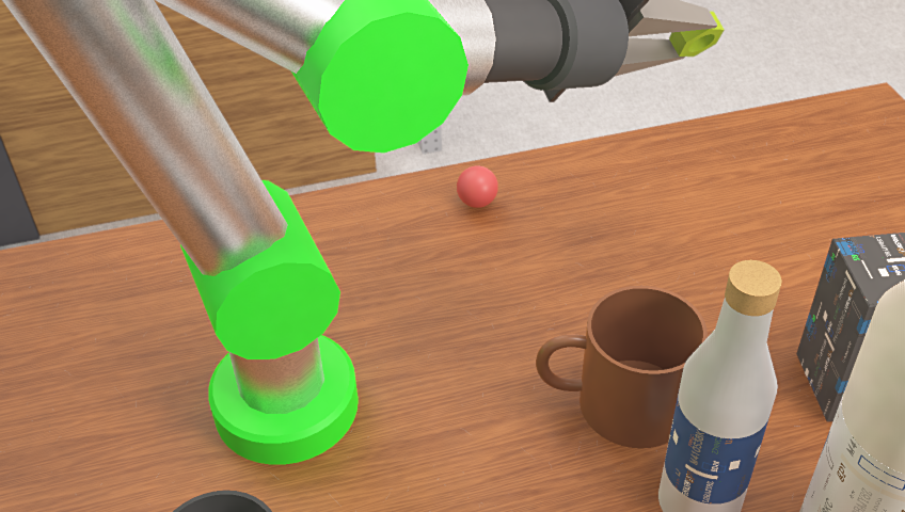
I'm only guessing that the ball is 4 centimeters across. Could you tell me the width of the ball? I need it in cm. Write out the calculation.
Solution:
Distance from the camera ≈ 99.8 cm
Edge pixels: (457, 187), (497, 187)
Apparent size = 497 - 457 = 40 px
Focal length ≈ 1060 px
Real size = distance from the camera · apparent size / focal length = 99.8 · 40 / 1060 = 3.8 cm
